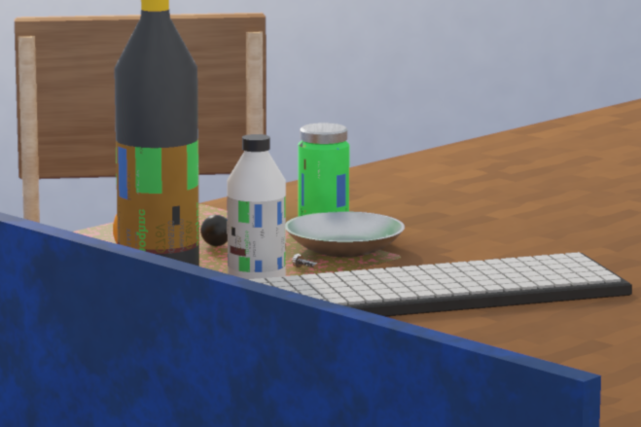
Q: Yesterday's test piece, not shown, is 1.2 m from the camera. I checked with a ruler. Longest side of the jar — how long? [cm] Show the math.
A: Depth: about 288.4 cm
Edges: (323, 124), (323, 211)
Span in pixels = 211 - 124 = 87 px
Focal length: about 2480 px
True span = depth * span in pixels / focal length = 288.4 * 87 / 2480 = 10.1 cm
